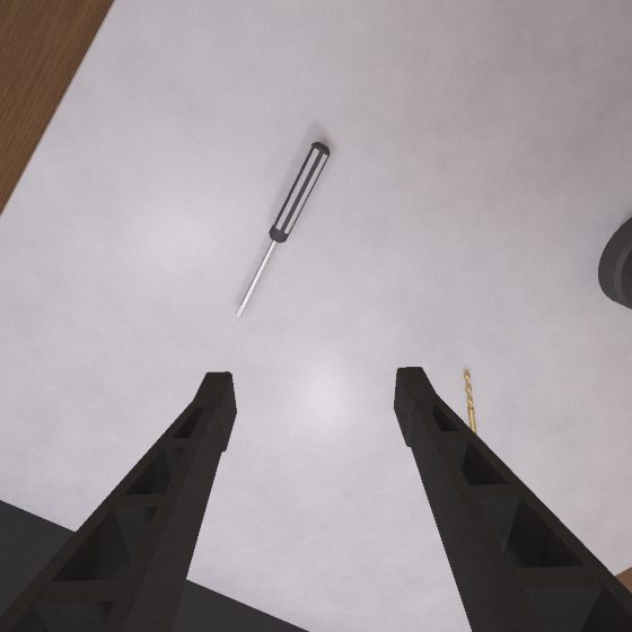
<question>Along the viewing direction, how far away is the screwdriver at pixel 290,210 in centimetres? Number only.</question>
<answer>25.9</answer>
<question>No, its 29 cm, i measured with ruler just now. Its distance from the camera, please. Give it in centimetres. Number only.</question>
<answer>29</answer>
